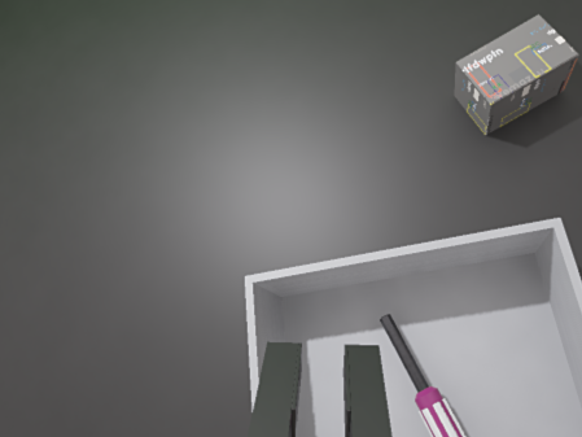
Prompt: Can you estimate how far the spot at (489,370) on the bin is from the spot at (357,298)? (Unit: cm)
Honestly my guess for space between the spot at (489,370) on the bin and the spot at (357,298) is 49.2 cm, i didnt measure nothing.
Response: 9.9

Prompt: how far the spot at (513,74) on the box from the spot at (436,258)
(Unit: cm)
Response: 14.1

